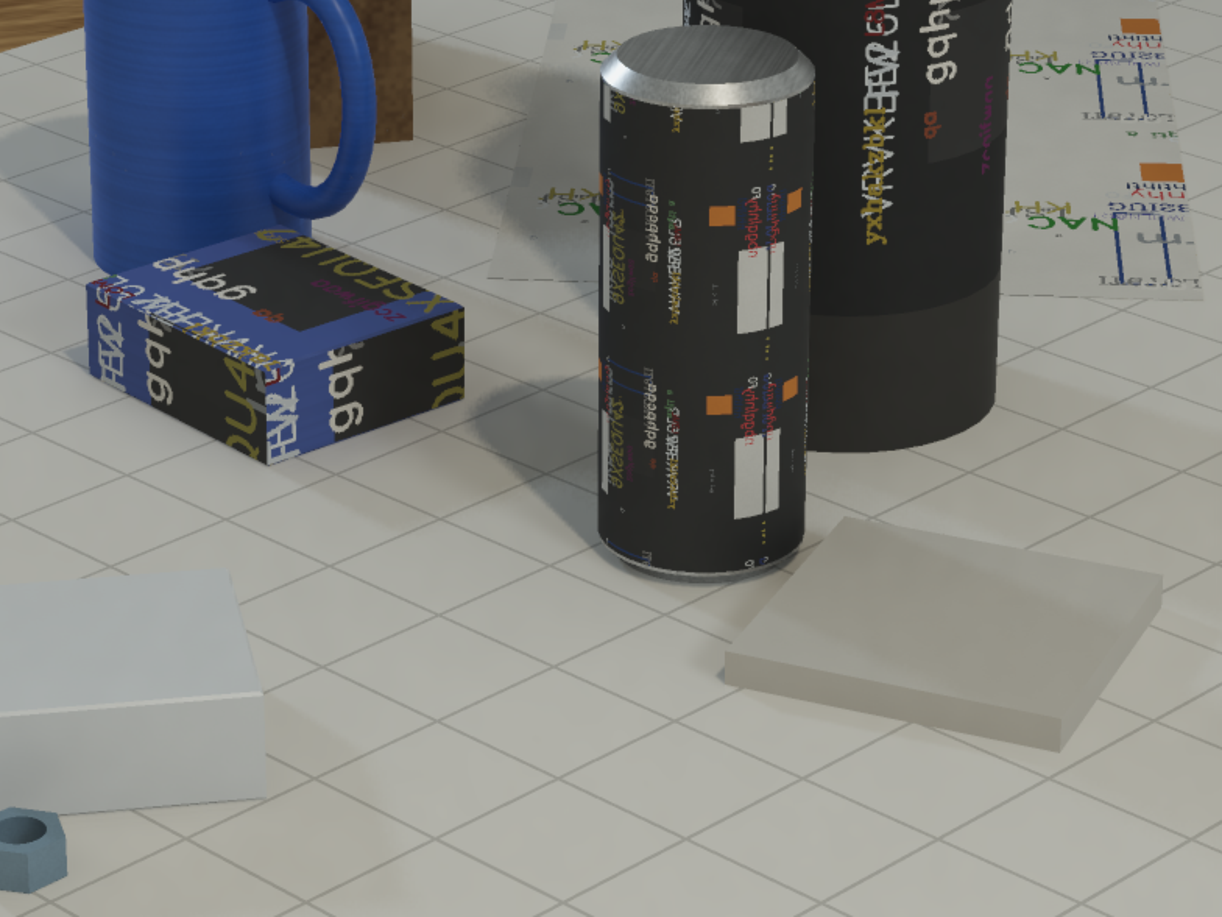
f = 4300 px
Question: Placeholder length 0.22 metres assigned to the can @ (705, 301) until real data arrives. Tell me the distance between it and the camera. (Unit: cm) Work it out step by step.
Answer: Real span ≈ 14.0 cm
Opposite edges: (701, 582), (708, 26)
Apparent span = sqrt((708 - 701)^2 + (582 - 26)^2) = 556 px
Depth = focal length * real span / apparent span = 4300 * 14.0 / 556 = 108.3 cm
